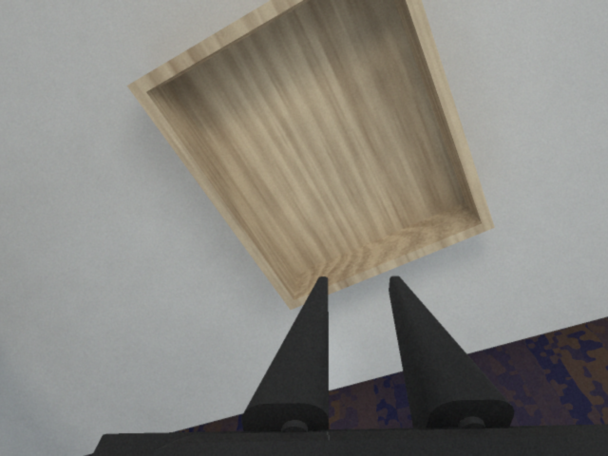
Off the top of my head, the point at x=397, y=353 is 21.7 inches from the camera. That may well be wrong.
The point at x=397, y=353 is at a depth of 13.7 inches.
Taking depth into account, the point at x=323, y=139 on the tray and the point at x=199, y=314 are 7.5 inches apart.
